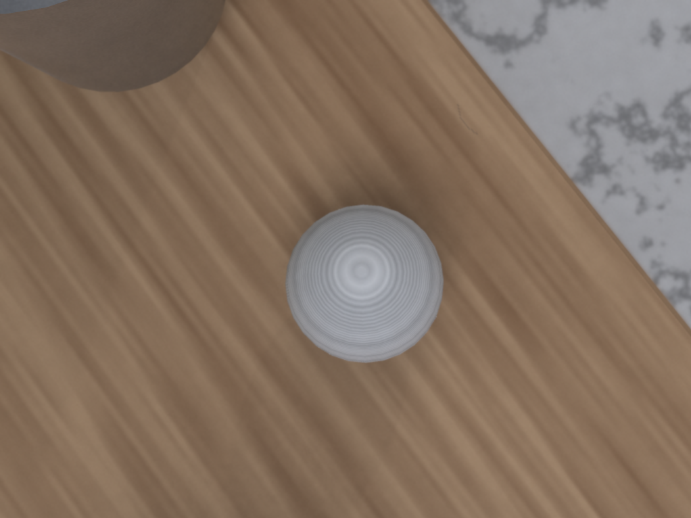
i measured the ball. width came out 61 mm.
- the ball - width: 61 mm.
